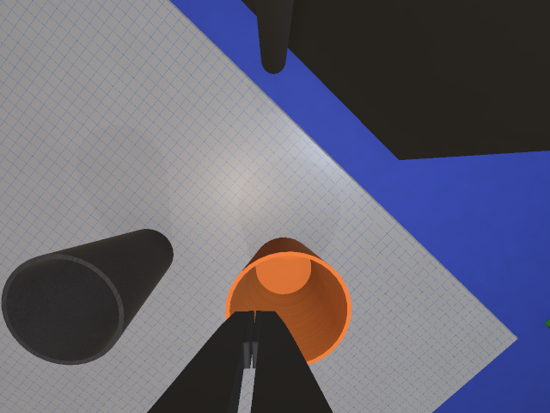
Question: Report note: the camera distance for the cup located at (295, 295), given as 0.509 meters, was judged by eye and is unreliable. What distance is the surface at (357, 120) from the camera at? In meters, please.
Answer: 0.928 meters

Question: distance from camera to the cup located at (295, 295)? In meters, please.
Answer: 0.253 meters

